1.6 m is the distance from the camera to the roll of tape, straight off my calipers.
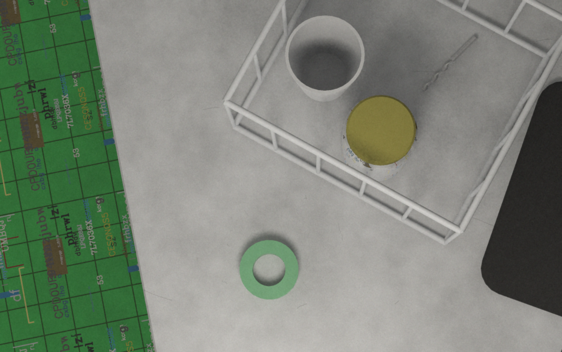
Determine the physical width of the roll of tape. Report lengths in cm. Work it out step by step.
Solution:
Distance from the camera: about 160.0 cm (from the question)
Edges: (239, 269), (298, 269)
Size in pixels = 298 - 239 = 59 px
Focal length: about 1430 px
Real size = distance from the camera * size in pixels / focal length = 160.0 * 59 / 1430 = 6.6 cm
